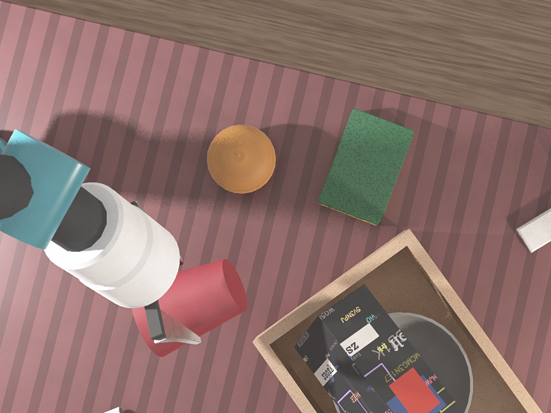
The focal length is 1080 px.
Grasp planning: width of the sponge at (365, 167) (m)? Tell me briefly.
I'd estimate 0.071 meters.

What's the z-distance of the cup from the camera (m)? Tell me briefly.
Close to 0.988 meters.

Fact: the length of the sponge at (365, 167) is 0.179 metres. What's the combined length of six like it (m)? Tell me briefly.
That comes to 1.074 meters.

